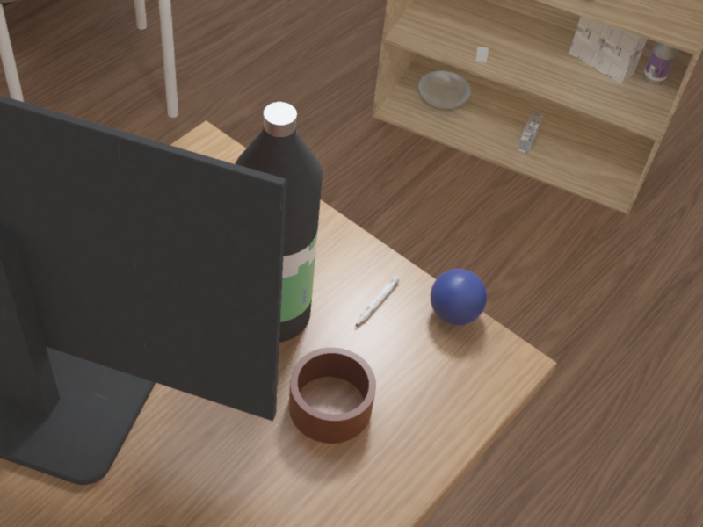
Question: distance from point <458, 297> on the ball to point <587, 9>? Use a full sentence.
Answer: The vector from point <458, 297> on the ball to point <587, 9> has a length of 1.328 m.

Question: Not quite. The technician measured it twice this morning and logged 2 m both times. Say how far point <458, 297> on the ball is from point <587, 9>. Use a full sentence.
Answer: The segment joining point <458, 297> on the ball and point <587, 9> has a length of 2 m.

